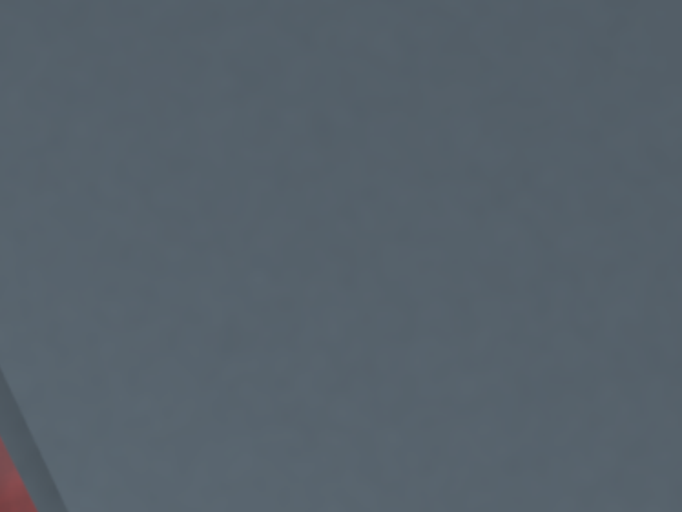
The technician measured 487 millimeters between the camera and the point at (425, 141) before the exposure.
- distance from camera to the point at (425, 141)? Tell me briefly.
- Depth: 487 millimeters.
